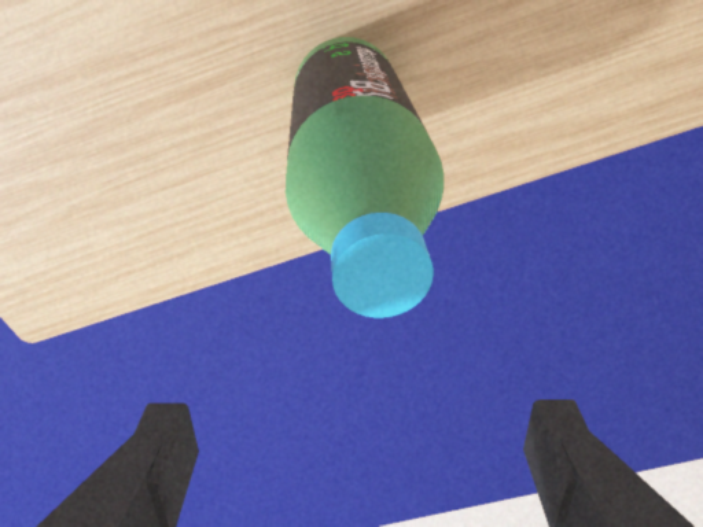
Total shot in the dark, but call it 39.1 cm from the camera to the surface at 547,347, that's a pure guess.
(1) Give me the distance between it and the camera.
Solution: 45.6 cm
